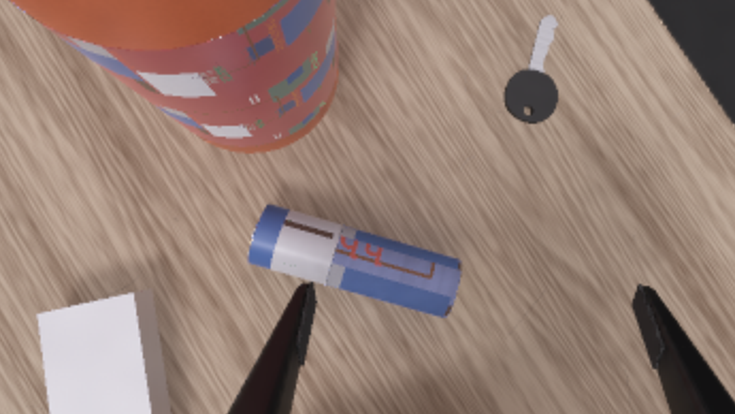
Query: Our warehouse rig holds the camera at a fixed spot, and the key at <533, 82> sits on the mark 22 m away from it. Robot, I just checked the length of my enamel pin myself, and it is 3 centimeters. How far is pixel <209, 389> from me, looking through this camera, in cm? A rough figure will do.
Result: About 21 centimeters
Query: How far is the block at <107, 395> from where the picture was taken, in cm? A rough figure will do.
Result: About 19 centimeters
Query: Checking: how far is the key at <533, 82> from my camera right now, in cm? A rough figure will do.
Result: That 22 m doesn't fit this picture. I'd estimate 22 centimeters.
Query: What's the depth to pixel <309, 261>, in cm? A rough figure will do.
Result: About 19 centimeters
